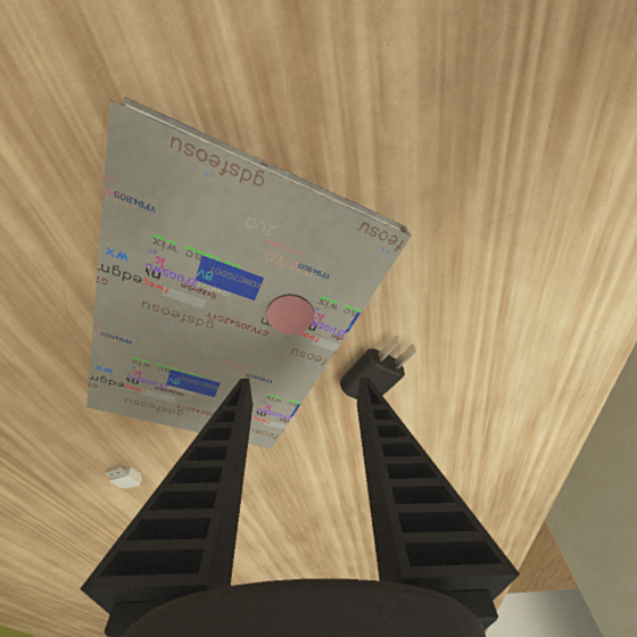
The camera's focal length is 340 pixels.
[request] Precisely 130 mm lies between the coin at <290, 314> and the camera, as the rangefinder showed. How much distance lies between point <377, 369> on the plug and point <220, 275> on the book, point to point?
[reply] 75 mm
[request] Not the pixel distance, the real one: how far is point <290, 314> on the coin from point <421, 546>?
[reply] 85 mm
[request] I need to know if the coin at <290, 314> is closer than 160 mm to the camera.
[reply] yes
